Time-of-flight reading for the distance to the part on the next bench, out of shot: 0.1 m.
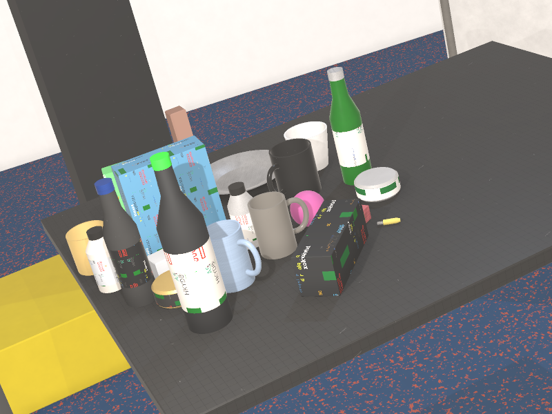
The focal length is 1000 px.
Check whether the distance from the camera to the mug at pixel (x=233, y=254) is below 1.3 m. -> no
